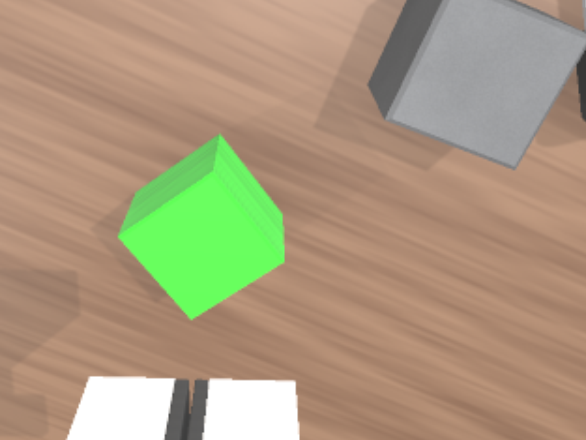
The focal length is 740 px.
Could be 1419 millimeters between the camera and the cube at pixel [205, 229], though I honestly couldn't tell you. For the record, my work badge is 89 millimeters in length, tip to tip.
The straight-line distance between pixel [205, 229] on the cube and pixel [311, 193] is 55 millimeters.
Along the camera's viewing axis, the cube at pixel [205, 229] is 239 millimeters out.
